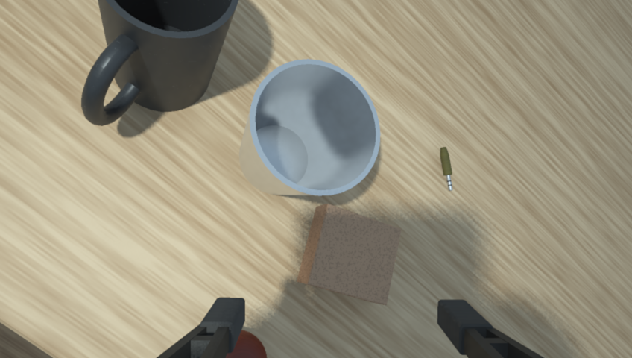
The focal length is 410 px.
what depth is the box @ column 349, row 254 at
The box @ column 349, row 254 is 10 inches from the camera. 10 inches
